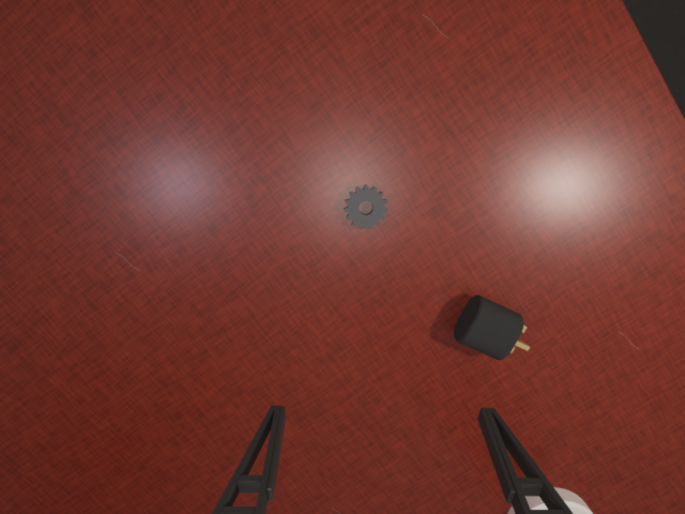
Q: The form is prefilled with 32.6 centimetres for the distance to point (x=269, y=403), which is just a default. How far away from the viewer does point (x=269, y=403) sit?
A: 38.7 centimetres
